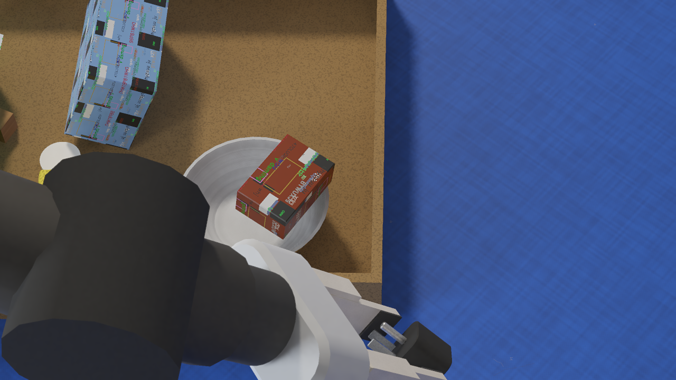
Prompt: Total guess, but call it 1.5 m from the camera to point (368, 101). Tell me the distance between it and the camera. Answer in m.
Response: 1.35

